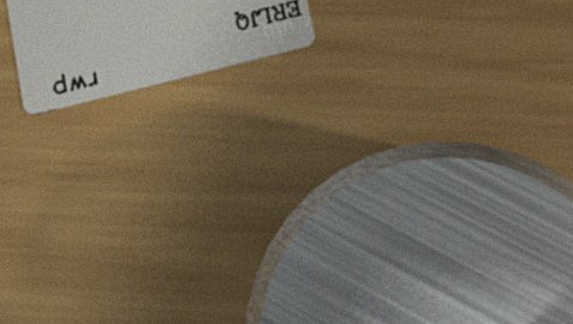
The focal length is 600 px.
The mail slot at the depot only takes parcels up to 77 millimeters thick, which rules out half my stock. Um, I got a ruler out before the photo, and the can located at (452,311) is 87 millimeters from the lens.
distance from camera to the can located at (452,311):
87 millimeters.
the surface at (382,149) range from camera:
117 millimeters.
